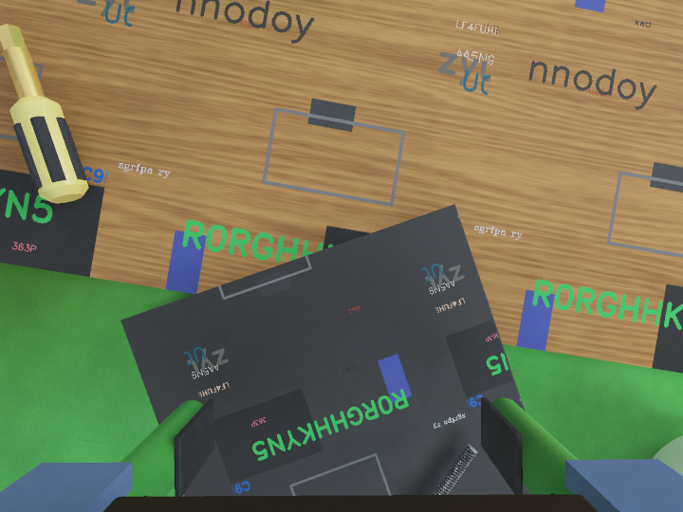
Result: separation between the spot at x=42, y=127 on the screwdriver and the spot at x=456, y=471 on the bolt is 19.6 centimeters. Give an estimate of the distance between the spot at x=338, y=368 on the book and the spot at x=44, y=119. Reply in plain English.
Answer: Straight line: 14.1 centimeters.
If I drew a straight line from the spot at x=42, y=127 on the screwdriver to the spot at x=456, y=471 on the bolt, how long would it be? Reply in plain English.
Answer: That's given as 19.6 centimeters.
